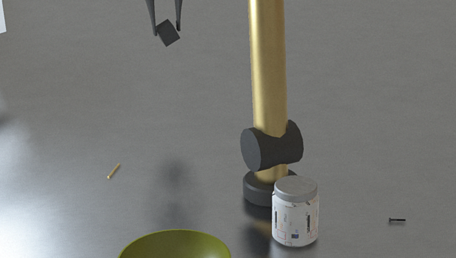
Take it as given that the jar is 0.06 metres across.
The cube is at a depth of 1.37 metres.
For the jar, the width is 0.06 metres.
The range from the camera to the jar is 0.95 metres.
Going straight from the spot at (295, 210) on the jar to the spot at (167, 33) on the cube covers 0.55 metres.
